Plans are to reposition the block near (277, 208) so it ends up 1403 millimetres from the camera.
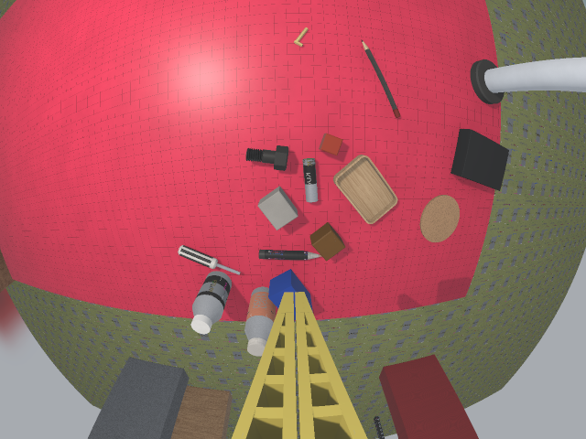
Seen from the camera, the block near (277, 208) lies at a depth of 334 millimetres.
